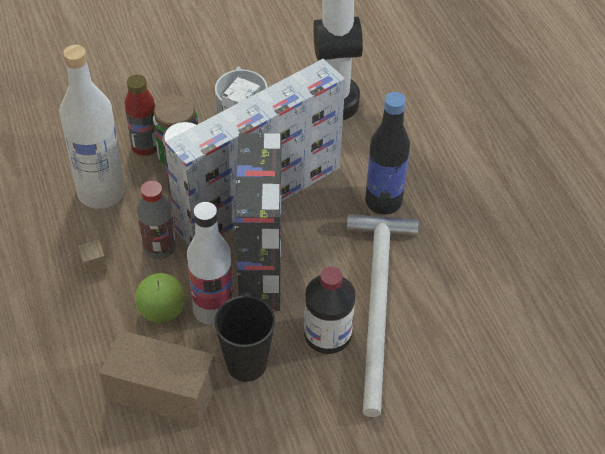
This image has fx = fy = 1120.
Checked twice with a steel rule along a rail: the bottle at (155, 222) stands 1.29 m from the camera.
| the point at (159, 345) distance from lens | 1.21 m |
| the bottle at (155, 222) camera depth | 1.29 m |
